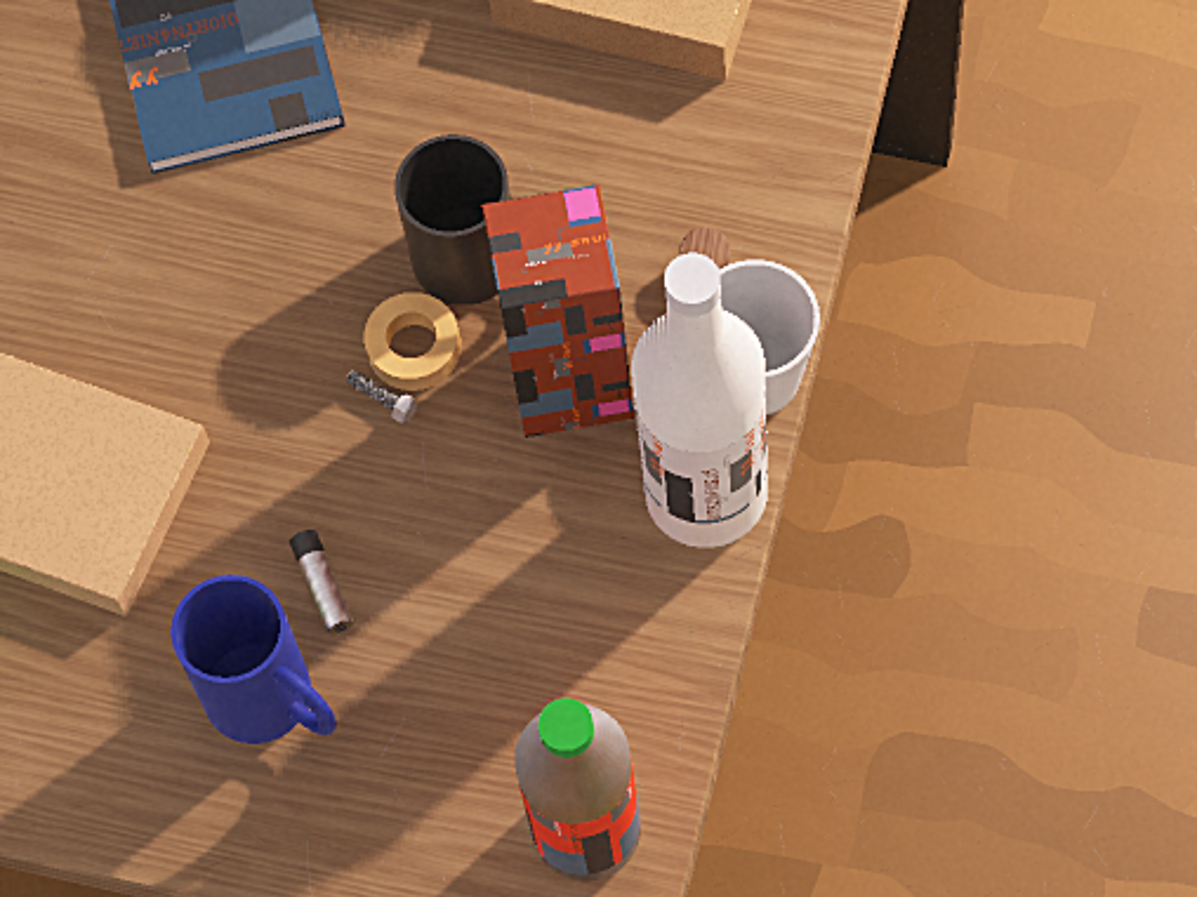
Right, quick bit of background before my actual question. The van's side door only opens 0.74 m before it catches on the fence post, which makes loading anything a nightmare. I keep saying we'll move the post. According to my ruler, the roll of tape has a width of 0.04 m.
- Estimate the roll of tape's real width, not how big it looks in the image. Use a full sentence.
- Width-wise, the roll of tape comes in at 0.04 m.
